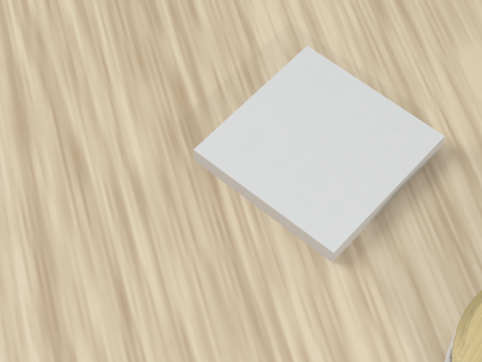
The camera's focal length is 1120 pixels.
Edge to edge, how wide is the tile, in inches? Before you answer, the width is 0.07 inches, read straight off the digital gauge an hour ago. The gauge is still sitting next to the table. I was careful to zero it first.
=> I think there's been a mix-up: it looks like 3.2 inches, not 0.07 inches.
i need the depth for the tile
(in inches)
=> Approximately 19.6 inches.
